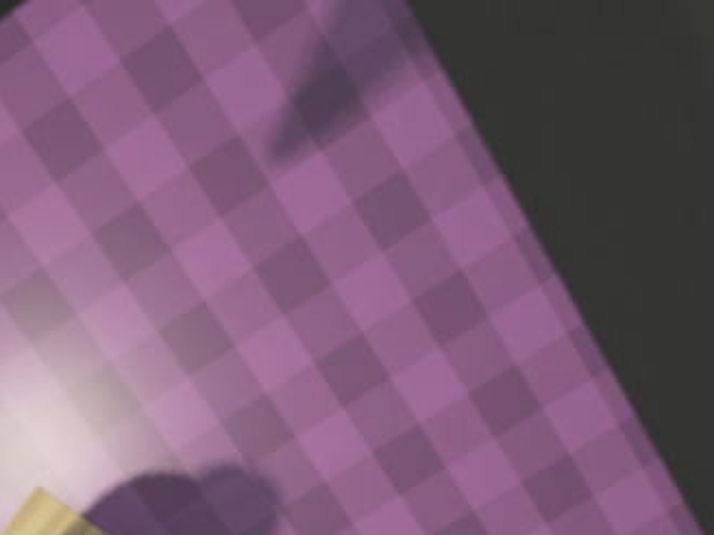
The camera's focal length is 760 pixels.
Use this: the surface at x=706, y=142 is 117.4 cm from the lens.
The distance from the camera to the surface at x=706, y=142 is 117.4 cm.
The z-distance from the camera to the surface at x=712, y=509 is 122.4 cm.
